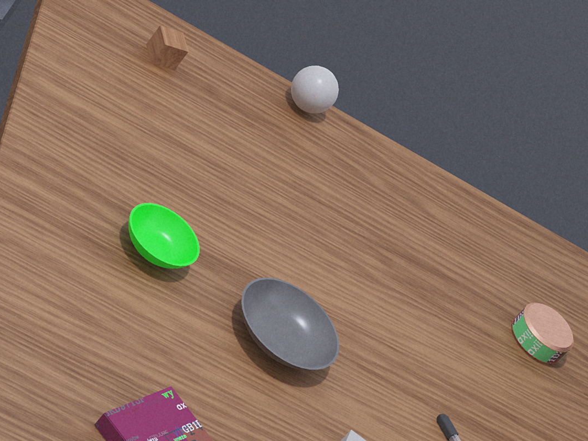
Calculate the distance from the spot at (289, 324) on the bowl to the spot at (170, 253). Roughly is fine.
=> 0.2m
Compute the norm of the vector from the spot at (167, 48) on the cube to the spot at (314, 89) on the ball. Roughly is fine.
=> 0.2m
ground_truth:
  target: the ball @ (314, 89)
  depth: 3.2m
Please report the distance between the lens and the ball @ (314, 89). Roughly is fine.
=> 3.2m
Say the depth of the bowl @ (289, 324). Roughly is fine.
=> 2.9m
